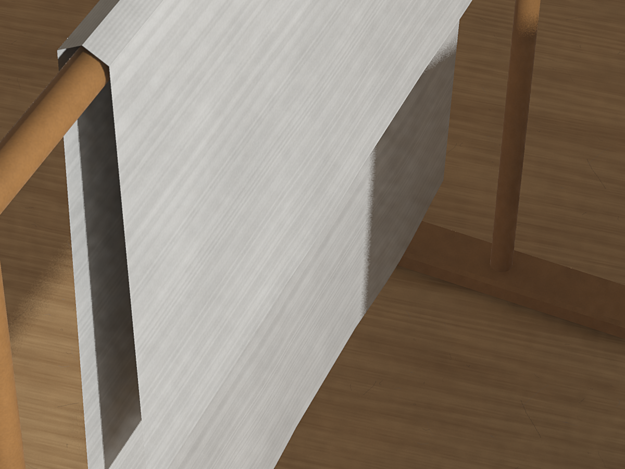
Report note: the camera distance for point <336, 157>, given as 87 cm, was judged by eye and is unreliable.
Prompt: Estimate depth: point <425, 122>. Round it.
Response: 99 cm

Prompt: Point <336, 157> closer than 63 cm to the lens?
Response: no

